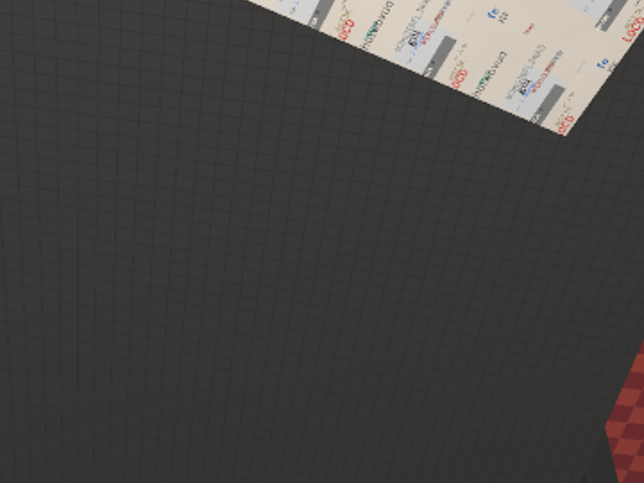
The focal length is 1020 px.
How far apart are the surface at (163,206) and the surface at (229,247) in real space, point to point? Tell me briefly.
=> Around 3.6 centimetres.
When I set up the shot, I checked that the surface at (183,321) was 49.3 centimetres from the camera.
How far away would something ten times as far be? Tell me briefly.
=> It works out to 493 centimetres.
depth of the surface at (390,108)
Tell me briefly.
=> 41.3 centimetres from the camera.
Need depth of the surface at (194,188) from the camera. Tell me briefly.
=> It's 44.3 centimetres away.
